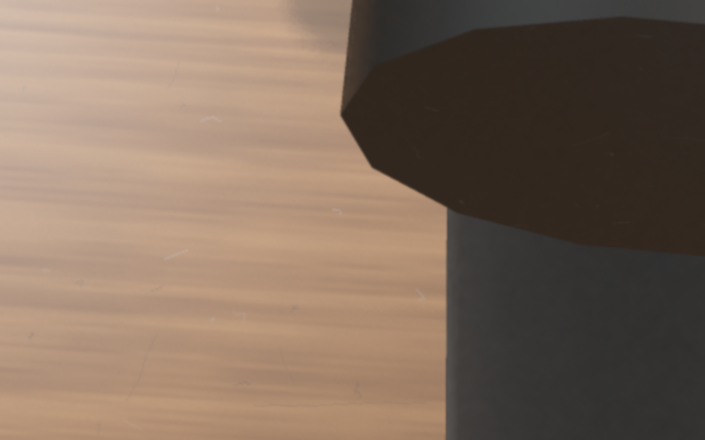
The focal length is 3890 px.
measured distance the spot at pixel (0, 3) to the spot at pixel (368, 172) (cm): 11.5
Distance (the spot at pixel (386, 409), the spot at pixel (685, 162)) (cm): 58.5
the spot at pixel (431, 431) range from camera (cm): 105.2
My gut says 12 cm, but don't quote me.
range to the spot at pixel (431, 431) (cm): 105.2
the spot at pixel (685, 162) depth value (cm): 47.4
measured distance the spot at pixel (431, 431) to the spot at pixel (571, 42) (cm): 61.7
